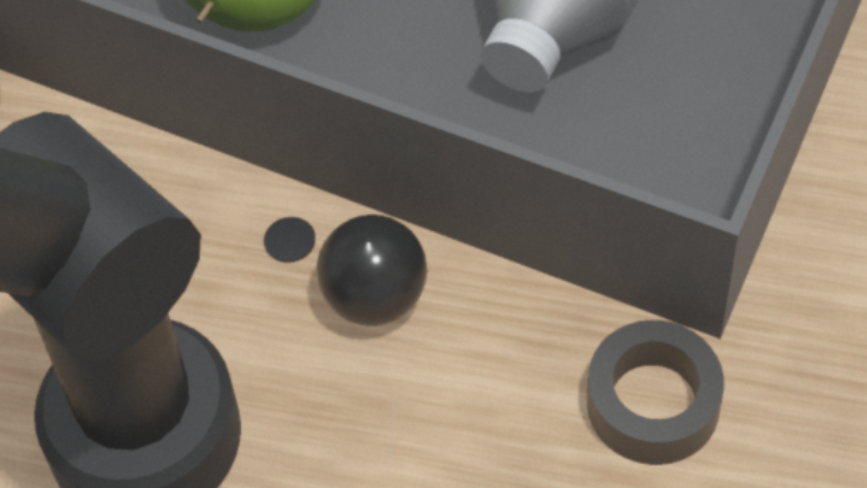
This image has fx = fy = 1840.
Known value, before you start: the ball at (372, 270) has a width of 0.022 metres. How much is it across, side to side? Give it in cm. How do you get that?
Actual span = 2.2 cm, as given
So the width is 2.2 cm.
